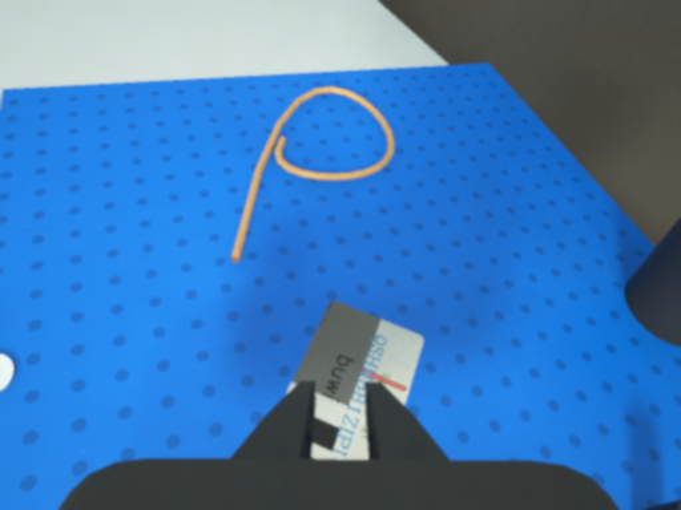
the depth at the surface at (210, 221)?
Approximately 27.2 centimeters.

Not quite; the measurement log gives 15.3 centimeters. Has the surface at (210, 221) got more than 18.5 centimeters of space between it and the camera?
no

